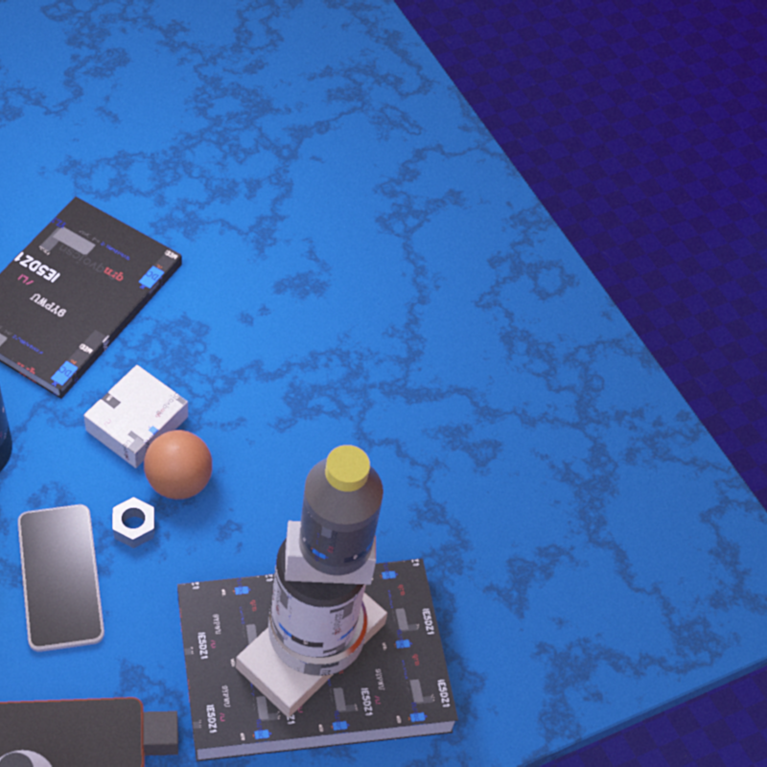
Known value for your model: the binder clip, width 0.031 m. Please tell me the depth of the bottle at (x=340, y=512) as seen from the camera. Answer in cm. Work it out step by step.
True size ≈ 5.4 cm
Endpoints: (303, 504), (379, 515)
Size in pixels = sqrt((379 - 303)^2 + (515 - 504)^2) = 77 px
Focal length ≈ 1410 px
Depth = focal length * true size / size in pixels = 1410 * 5.4 / 77 = 98.9 cm
